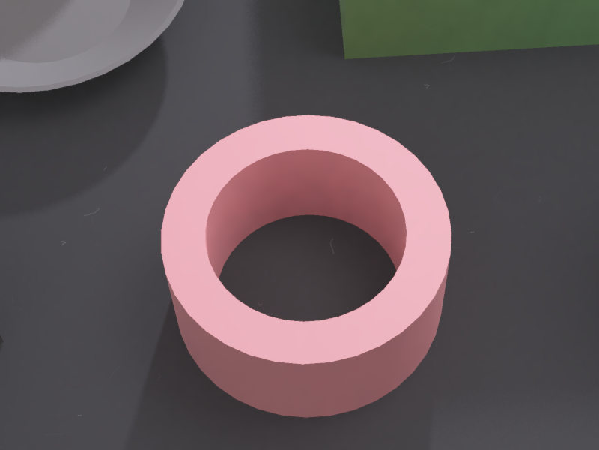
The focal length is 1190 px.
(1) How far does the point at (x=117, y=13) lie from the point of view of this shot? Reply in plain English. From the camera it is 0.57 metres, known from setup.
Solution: The camera is separated from the point at (x=117, y=13) by 0.57 metres.
